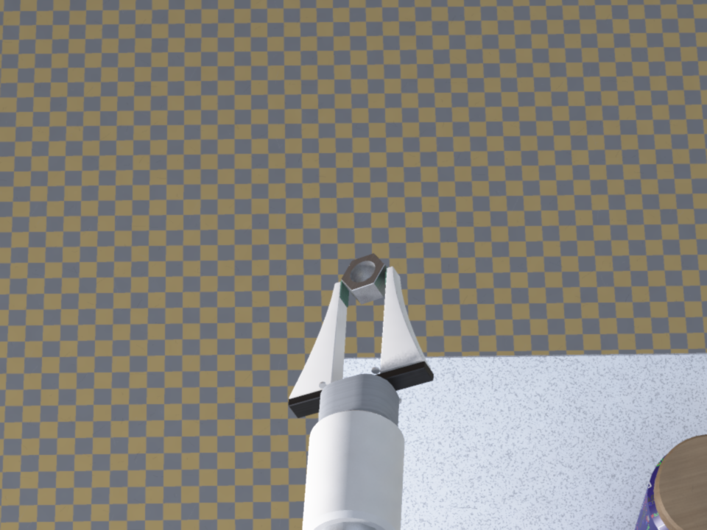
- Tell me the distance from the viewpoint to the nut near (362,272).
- About 1.66 meters.
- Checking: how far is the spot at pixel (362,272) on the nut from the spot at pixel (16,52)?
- About 1.31 meters.
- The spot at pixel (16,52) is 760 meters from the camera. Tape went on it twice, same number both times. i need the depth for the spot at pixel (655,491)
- About 1.79 meters.
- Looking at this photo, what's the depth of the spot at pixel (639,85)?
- About 2.89 meters.
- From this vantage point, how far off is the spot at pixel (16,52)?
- 760 meters can't be right. It looks like about 2.9 meters.
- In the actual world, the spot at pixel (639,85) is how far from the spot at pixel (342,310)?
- About 1.3 meters.
